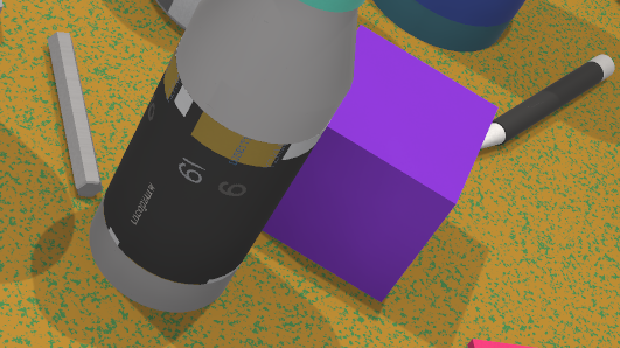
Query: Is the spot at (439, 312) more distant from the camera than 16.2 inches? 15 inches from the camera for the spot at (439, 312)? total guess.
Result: Yes
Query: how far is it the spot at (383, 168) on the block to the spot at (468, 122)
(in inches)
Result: That's roughly 1.7 inches.
